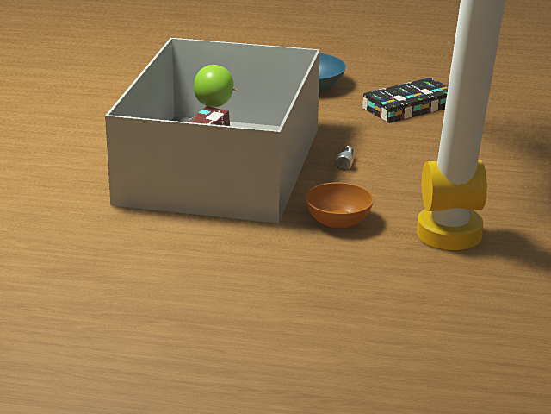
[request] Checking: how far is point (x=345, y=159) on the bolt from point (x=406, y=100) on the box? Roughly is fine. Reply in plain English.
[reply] Roughly 1 foot.
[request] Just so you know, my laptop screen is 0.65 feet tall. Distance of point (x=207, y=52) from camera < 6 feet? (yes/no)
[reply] No.
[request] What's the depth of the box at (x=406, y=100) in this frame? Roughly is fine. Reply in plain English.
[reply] The depth is 8 feet.
